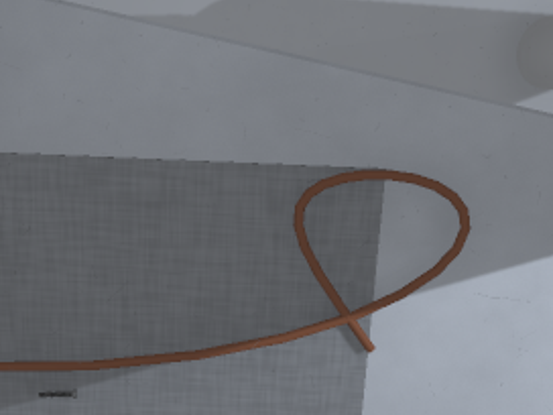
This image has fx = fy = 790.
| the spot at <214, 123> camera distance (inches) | 15.7 |
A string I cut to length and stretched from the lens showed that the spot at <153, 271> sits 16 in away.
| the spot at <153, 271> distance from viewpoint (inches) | 16 |
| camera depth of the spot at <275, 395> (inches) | 16.6 |
